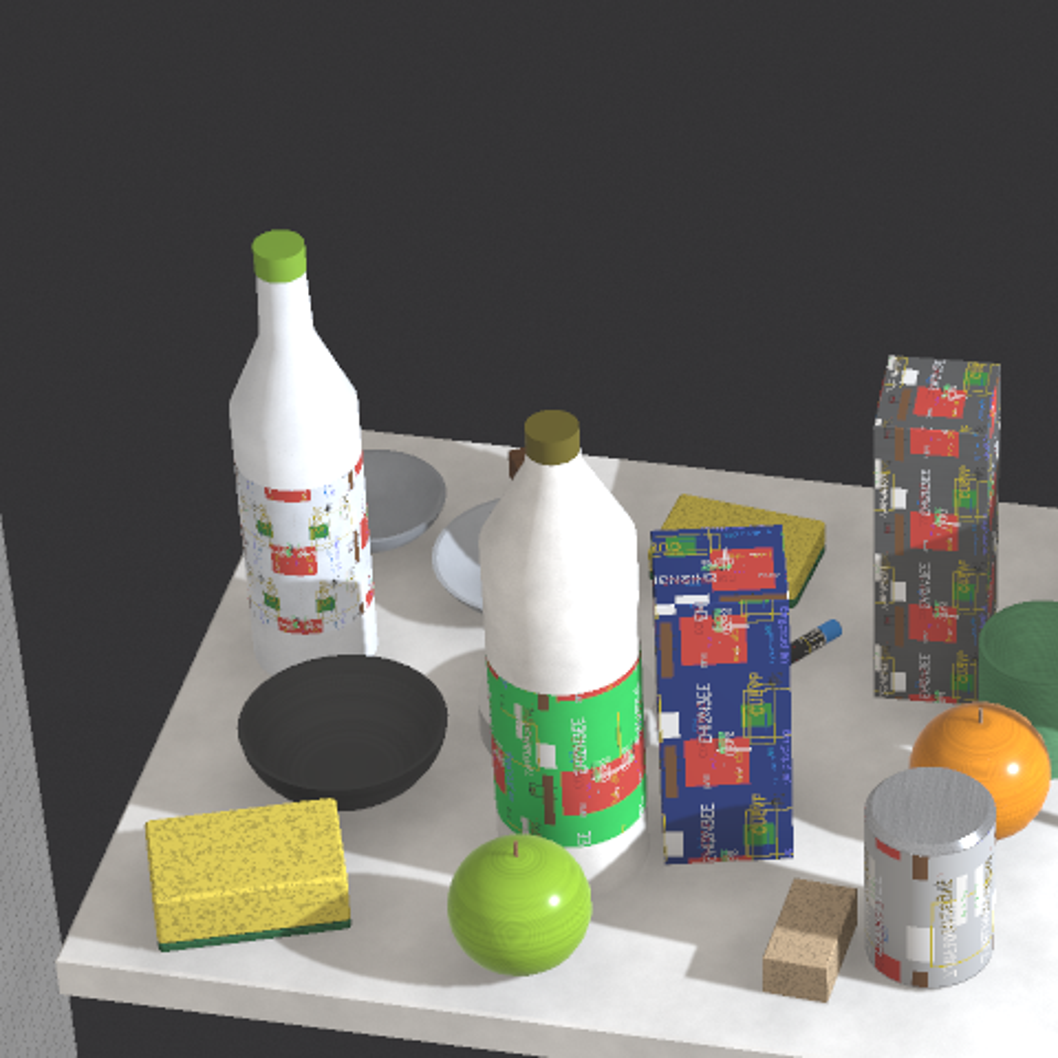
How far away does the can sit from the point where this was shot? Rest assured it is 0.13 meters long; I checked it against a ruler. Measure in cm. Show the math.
Actual span = 13.0 cm (from the question)
Endpoints: (930, 768), (930, 988)
Span in the image = 988 - 768 = 220 px
Focal length ~ 4950 px
Distance = focal length * actual span / span in the image = 4950 * 13.0 / 220 = 292.5 cm
